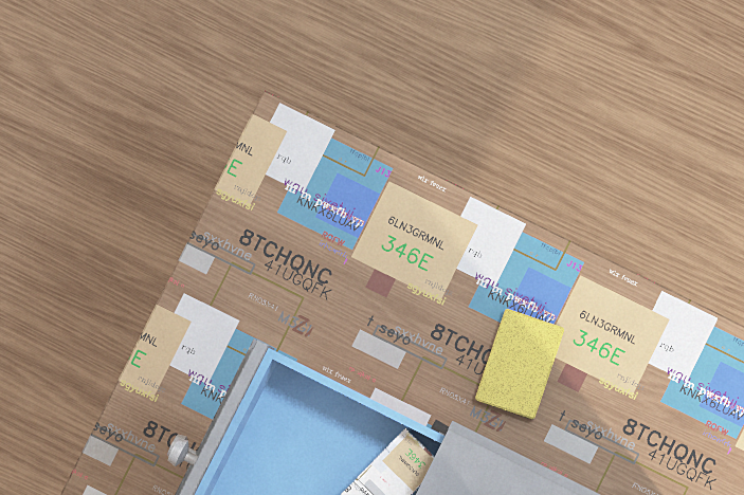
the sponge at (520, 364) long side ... 0.11 metres
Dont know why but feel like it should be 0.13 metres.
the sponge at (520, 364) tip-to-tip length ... 0.11 metres
